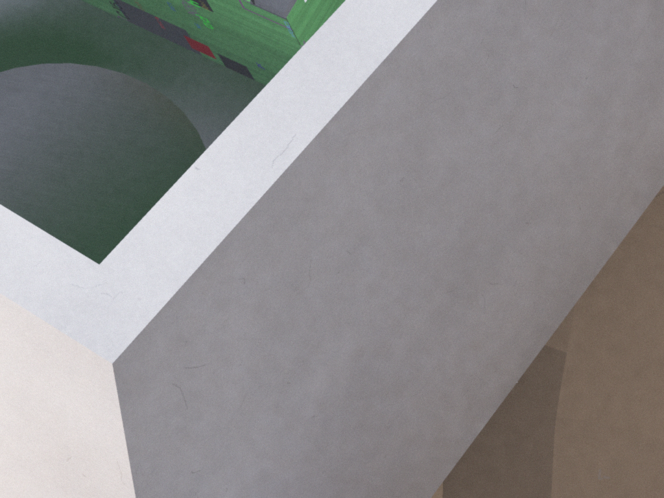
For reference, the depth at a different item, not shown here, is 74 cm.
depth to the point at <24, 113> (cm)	59
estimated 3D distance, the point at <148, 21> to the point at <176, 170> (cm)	11
